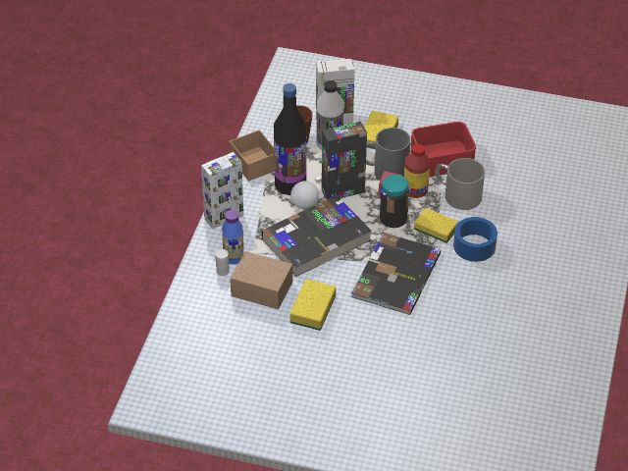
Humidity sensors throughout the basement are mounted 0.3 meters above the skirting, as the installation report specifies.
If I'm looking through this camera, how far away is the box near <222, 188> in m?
The depth is 3.62 meters.
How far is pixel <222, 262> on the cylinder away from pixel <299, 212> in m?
Somewhere around 0.24 meters.
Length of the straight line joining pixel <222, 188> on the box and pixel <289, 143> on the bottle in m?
roughly 0.19 meters
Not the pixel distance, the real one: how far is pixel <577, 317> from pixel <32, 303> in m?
Approximately 1.8 meters.
